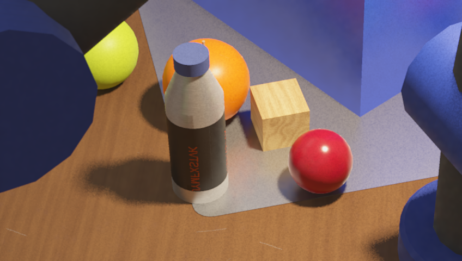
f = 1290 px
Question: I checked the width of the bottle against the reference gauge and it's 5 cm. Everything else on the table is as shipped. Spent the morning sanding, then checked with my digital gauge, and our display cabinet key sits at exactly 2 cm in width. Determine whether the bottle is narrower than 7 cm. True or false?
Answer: True.

